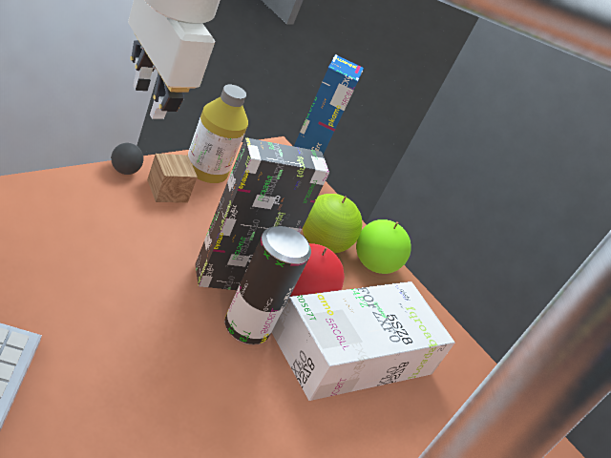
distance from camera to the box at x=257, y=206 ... 0.834 meters.
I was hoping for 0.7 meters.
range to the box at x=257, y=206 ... 0.834 meters.
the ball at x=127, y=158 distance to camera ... 0.972 meters.
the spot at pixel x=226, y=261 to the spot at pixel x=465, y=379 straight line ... 0.319 meters.
